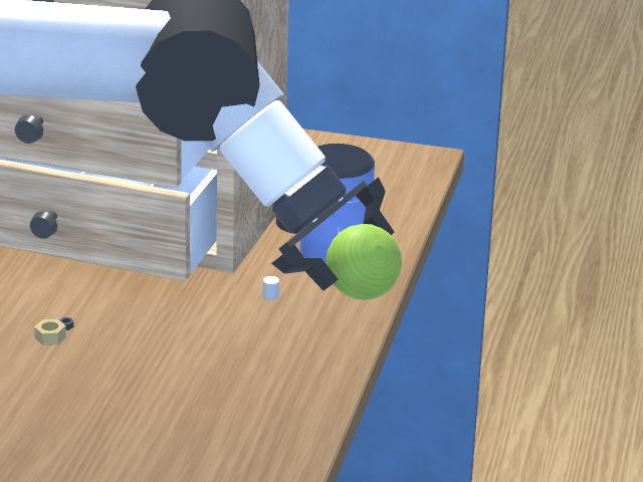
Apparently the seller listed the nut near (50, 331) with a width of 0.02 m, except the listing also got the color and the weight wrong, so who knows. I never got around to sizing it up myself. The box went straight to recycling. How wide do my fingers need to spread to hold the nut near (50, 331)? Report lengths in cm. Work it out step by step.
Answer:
Depth ≈ 191.9 cm
Opposite edges: (34, 332), (65, 332)
Size in pixels = 65 - 34 = 31 px
Focal length ≈ 2010 px
Physical size = depth · size in pixels / focal length = 191.9 · 31 / 2010 = 3.0 cm
